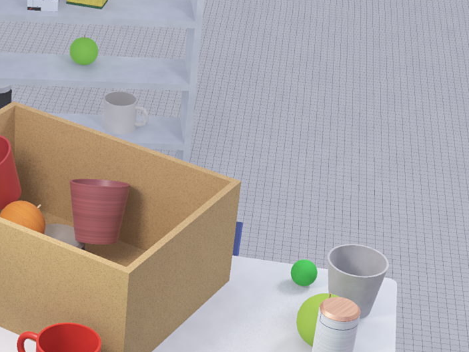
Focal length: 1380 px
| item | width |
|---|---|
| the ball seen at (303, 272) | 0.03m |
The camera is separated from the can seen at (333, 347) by 1.37m.
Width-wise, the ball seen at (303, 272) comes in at 0.03m.
